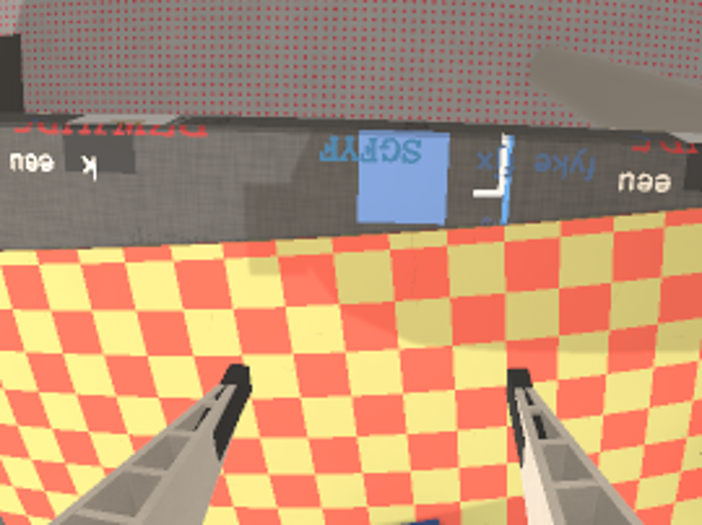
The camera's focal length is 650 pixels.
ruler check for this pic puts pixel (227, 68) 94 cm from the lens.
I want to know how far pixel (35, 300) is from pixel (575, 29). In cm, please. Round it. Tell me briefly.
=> 85 cm
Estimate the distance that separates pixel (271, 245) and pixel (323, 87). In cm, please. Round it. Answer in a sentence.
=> I get 75 cm.
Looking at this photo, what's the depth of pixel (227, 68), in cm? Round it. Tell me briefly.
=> From what you told me, 94 cm.
